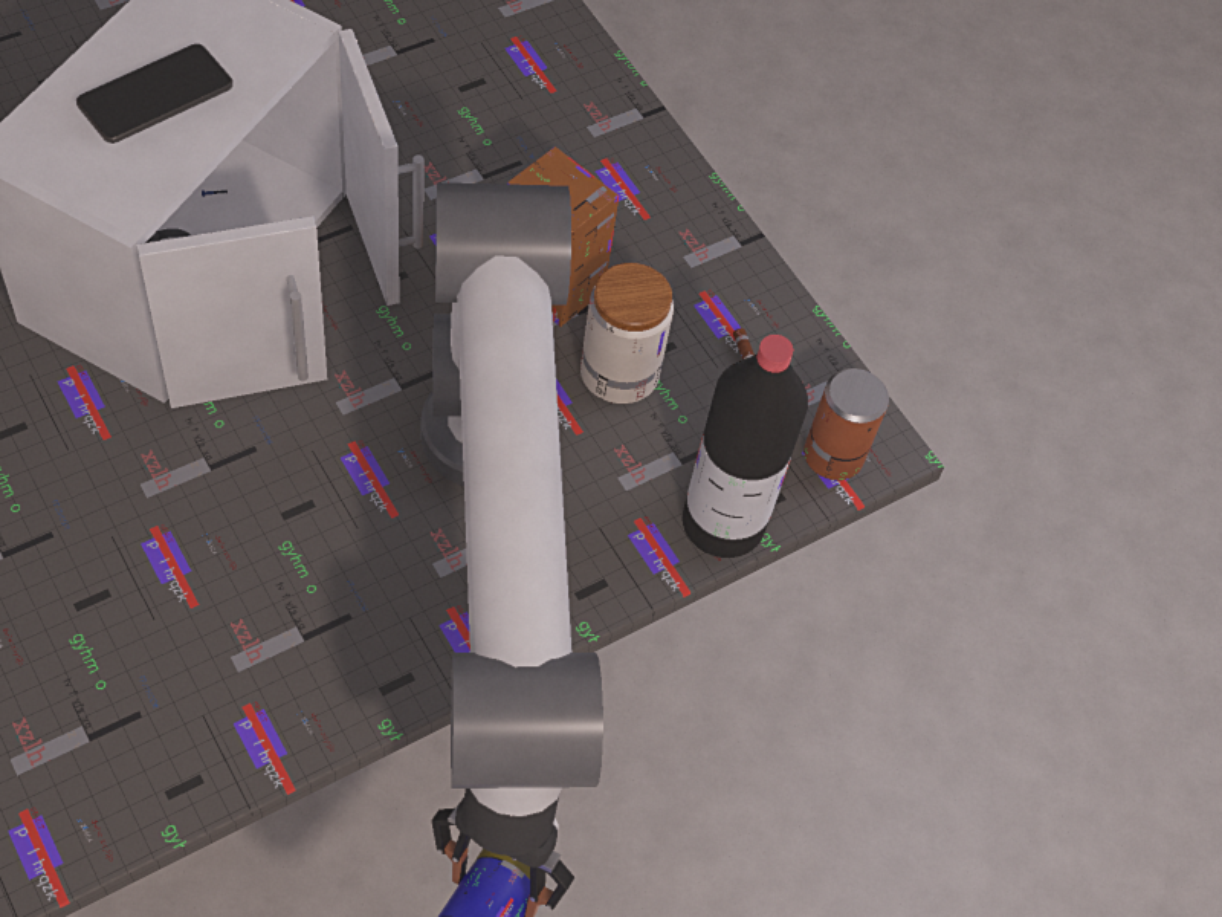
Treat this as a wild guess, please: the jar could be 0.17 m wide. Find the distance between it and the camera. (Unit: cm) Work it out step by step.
Actual size ~ 8.2 cm
Opposite edges: (587, 327), (666, 338)
Size in the image = sqrt((666 - 587)**2 + (338 - 327)**2) = 80 px
Focal length ~ 1750 px
Depth = focal length * actual size / size in the image = 1750 * 8.2 / 80 = 179.4 cm
